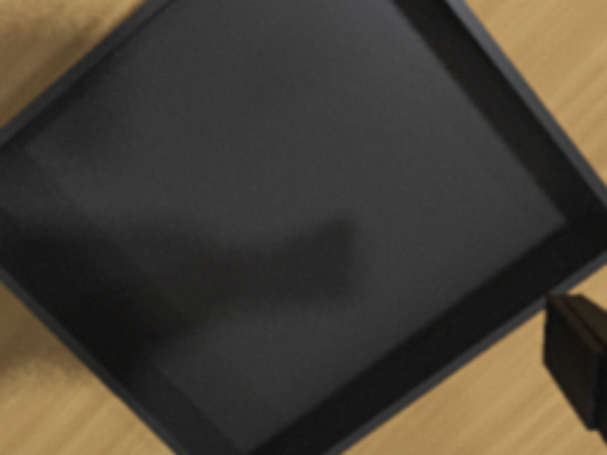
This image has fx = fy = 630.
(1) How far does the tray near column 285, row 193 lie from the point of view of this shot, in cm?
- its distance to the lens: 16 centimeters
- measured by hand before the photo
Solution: 16 cm
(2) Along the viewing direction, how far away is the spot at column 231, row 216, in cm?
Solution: 16.2 cm
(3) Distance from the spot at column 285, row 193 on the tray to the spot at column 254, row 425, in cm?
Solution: 6.8 cm
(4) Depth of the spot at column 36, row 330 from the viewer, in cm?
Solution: 17.6 cm
